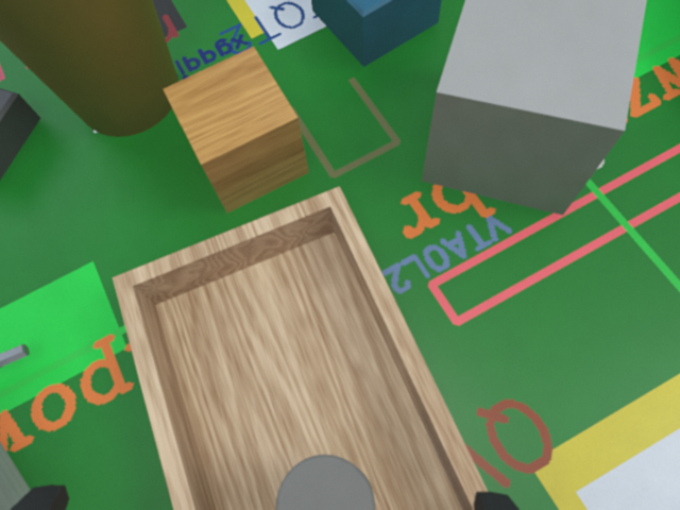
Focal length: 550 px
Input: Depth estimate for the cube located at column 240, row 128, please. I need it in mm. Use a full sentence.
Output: The depth of the cube located at column 240, row 128 is 187mm.
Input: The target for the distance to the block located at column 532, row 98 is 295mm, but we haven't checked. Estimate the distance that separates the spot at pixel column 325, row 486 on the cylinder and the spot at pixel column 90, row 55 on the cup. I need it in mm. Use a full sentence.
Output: Taking depth into account, the spot at pixel column 325, row 486 on the cylinder and the spot at pixel column 90, row 55 on the cup are 159mm apart.
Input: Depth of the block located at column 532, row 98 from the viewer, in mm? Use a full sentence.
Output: The z-distance from the camera to the block located at column 532, row 98 is 165mm.
